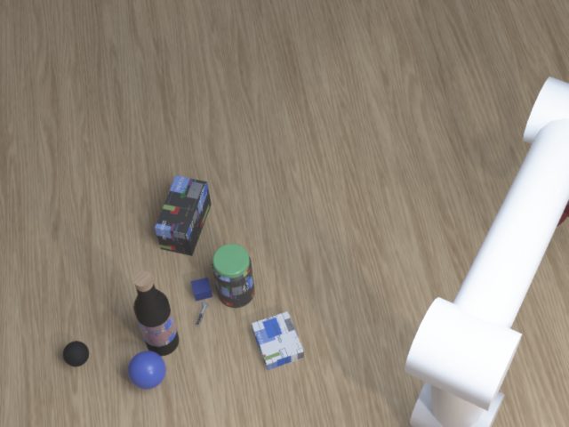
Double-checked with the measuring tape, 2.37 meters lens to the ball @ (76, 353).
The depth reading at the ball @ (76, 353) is 2.37 meters.
